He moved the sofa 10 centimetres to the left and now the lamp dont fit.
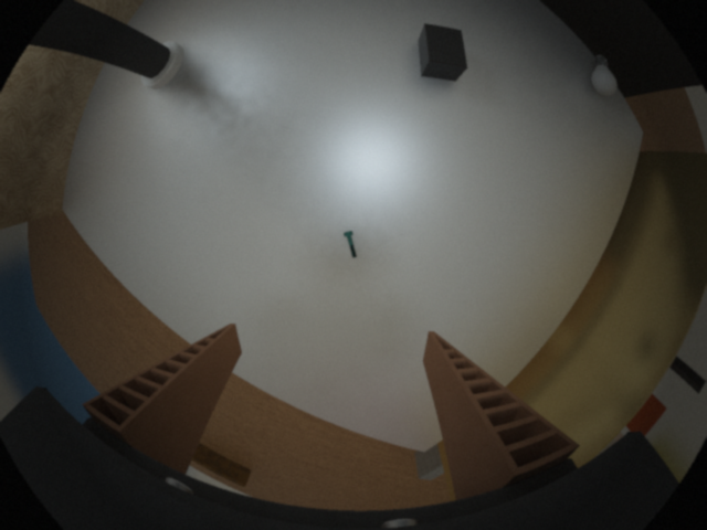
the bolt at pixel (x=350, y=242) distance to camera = 30 centimetres
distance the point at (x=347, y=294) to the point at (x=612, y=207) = 52 centimetres
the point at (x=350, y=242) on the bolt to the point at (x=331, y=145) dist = 12 centimetres
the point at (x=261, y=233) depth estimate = 31 centimetres
